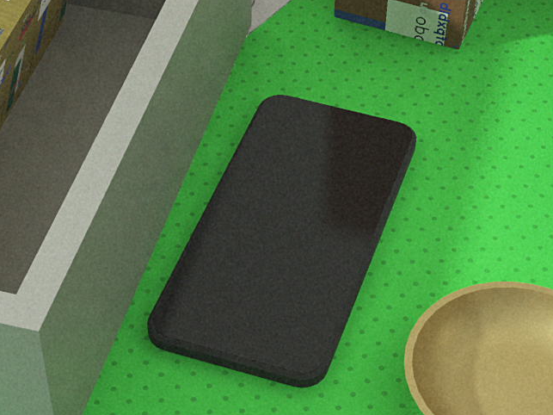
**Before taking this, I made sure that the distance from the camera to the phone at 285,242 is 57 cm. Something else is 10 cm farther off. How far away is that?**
67 cm

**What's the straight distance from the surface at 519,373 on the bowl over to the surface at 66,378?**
about 17 cm

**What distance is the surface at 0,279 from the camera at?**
about 56 cm

